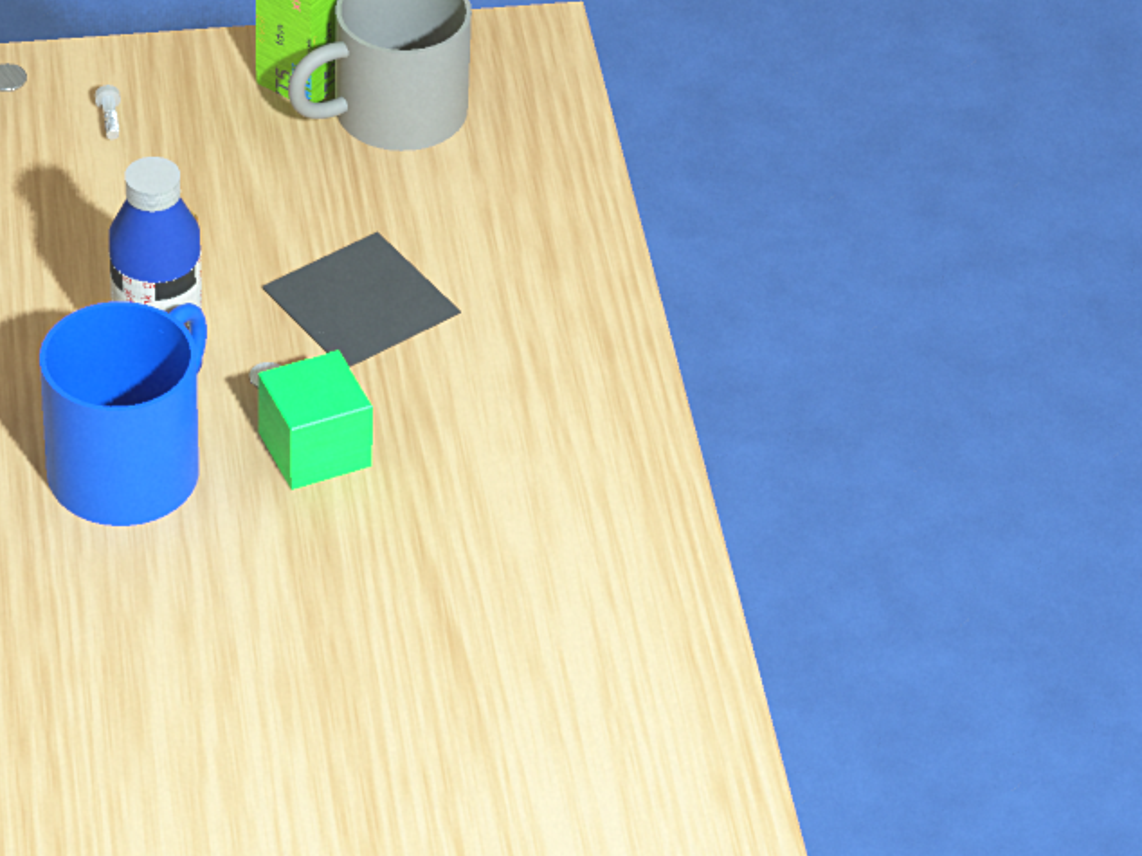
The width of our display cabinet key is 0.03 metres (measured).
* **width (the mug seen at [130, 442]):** 0.08 metres
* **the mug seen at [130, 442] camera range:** 2.11 metres
